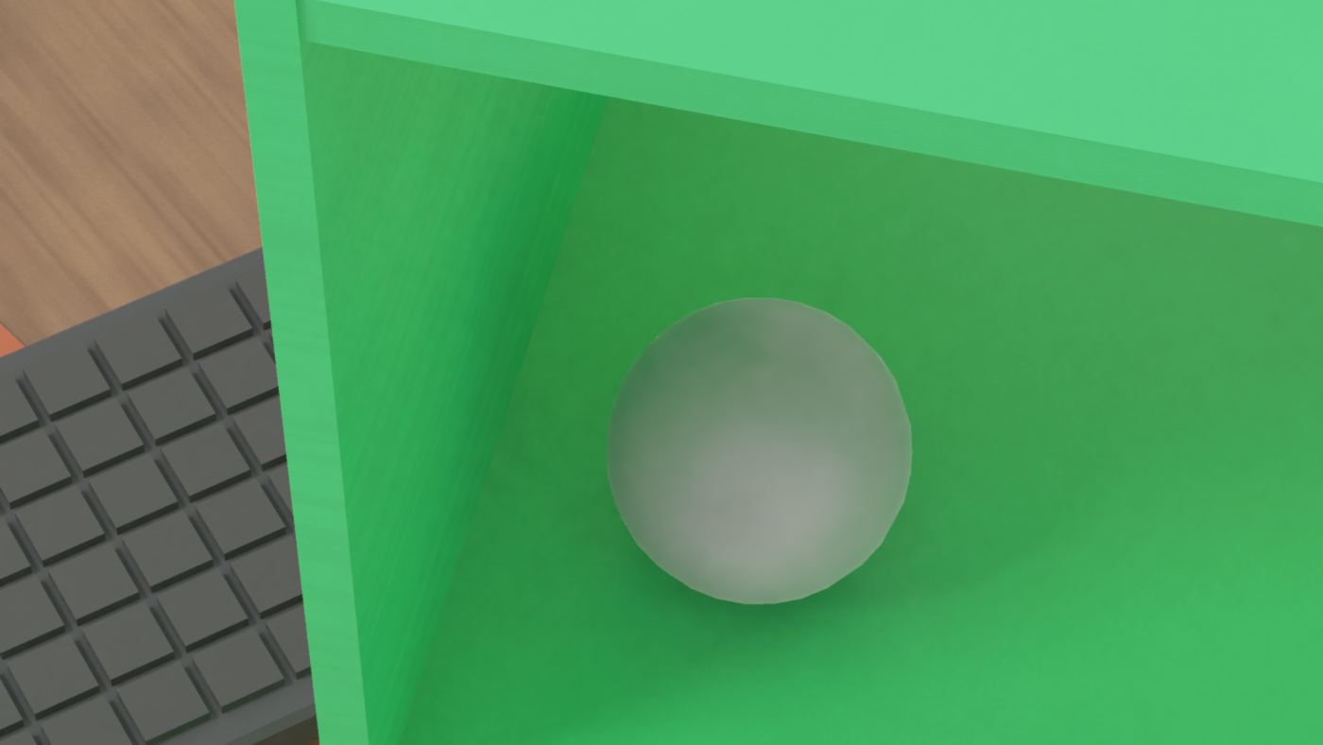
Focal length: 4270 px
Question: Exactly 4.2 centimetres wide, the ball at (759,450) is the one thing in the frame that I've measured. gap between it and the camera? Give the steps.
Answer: Real size = 4.2 cm (from the question)
Edge pixels: (607, 450), (911, 450)
Size in the image = 911 - 607 = 304 px
Depth = focal length · real size / size in the image = 4270 · 4.2 / 304 = 59.0 cm
